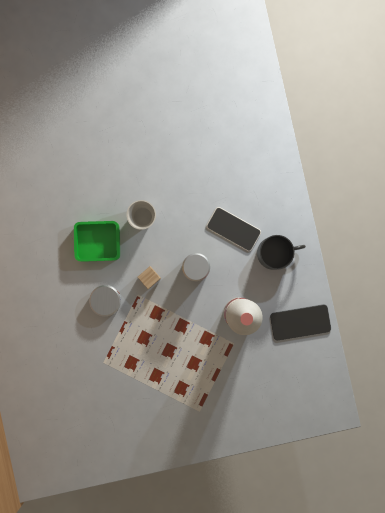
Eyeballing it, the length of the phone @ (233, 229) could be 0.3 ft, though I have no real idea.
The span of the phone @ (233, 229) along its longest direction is 0.5 ft.
